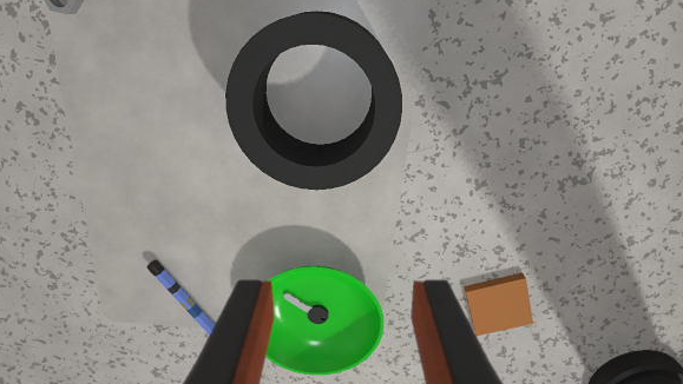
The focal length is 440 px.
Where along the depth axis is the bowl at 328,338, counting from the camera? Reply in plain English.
The depth of the bowl at 328,338 is 40 cm.
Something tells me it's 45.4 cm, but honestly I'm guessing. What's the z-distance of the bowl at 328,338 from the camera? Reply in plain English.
The bowl at 328,338 has a depth from the camera of 40 cm.
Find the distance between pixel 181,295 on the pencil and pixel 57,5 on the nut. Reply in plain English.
Between pixel 181,295 on the pencil and pixel 57,5 on the nut, the distance is 23.5 cm.
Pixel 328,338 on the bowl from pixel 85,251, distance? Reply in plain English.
As the crow flies, pixel 328,338 on the bowl to pixel 85,251 is 22.5 cm.
